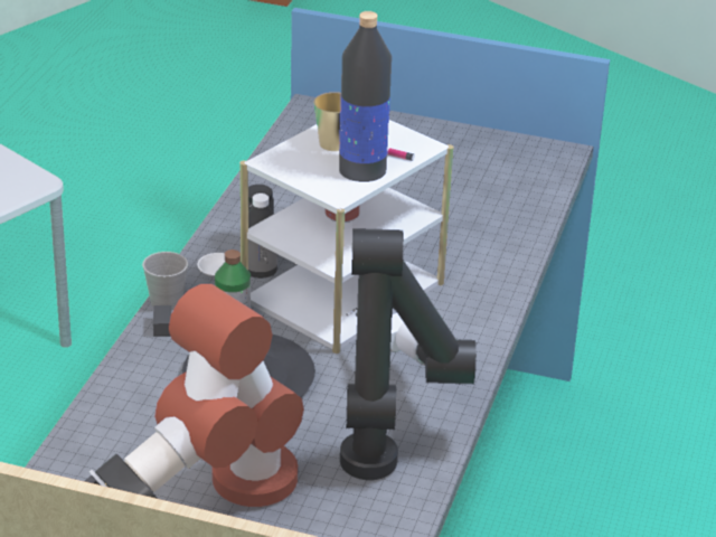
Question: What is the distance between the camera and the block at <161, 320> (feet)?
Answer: 11.1 feet

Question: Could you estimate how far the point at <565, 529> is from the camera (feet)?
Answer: 13 feet

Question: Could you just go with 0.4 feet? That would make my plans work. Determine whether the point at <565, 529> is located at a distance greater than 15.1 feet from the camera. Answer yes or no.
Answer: No

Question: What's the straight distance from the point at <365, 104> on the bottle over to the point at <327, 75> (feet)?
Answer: 3.2 feet

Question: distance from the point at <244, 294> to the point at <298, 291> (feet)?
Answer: 0.6 feet

